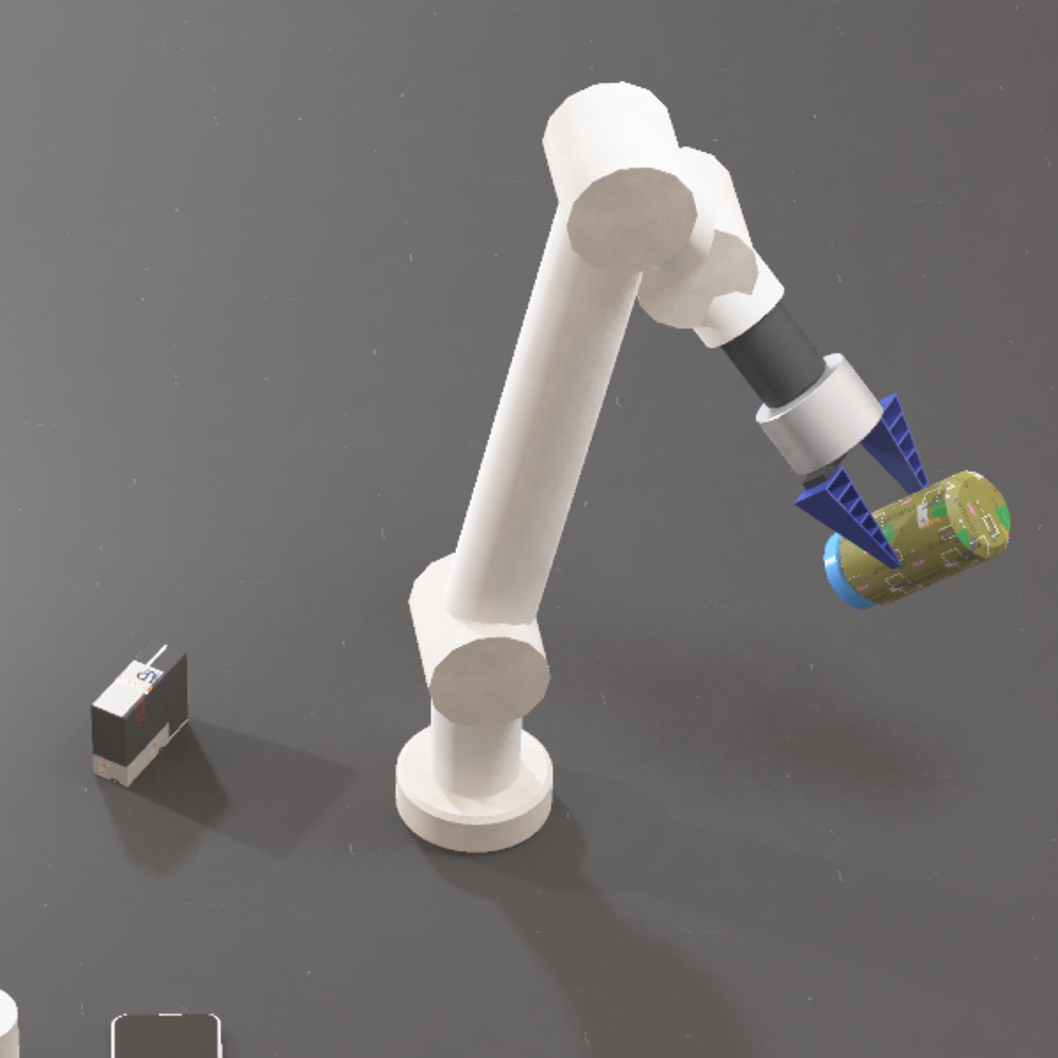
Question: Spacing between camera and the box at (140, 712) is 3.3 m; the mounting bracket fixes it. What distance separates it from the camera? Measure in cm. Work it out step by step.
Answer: Distance from the camera = 330.0 cm (from the question)
Answer: 330.0 cm
